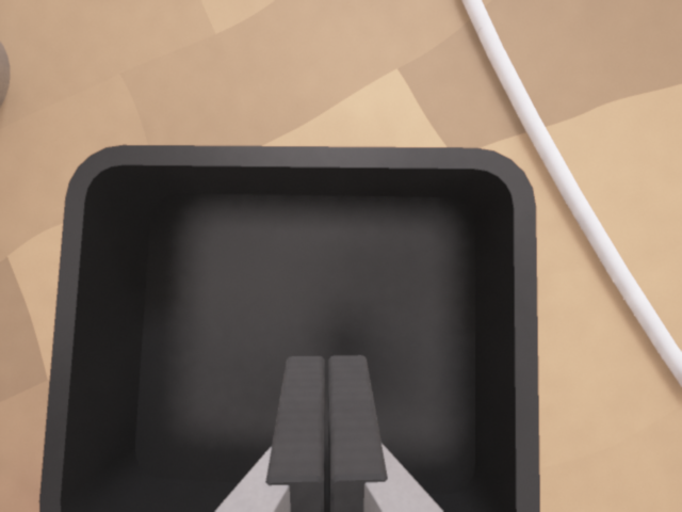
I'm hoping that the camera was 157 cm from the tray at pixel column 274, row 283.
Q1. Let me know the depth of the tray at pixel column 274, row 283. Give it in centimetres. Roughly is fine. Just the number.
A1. 12

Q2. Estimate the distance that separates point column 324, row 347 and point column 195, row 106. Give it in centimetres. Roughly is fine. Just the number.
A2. 10

